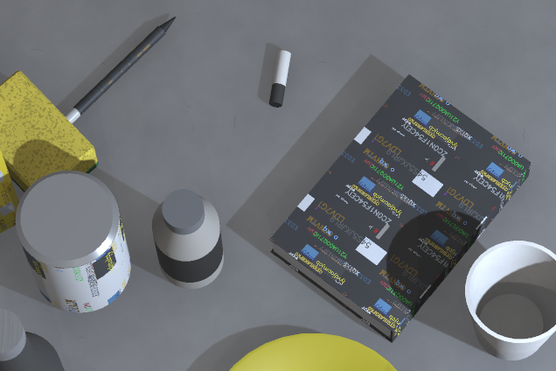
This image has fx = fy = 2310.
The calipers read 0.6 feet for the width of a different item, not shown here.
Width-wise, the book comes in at 0.4 feet.
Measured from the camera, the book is 5.7 feet away.
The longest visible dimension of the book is 0.6 feet.
